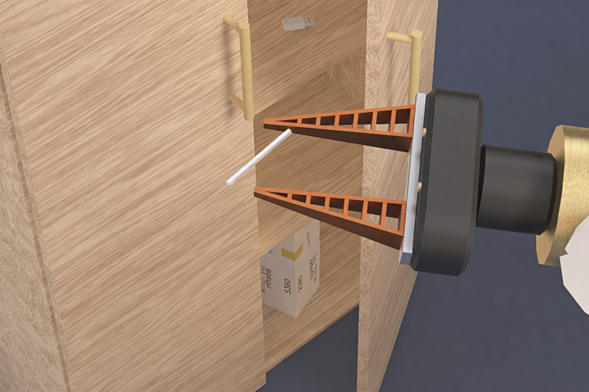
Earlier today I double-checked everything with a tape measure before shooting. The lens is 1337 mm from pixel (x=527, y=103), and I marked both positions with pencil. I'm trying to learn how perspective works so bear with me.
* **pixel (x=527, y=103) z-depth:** 1337 mm.
